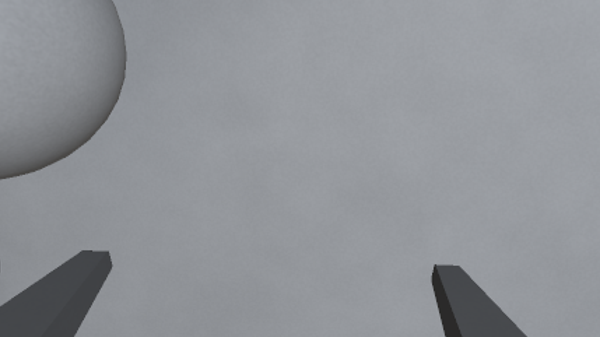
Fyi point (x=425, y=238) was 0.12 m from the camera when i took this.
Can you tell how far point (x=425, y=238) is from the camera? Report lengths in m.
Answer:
0.12 m
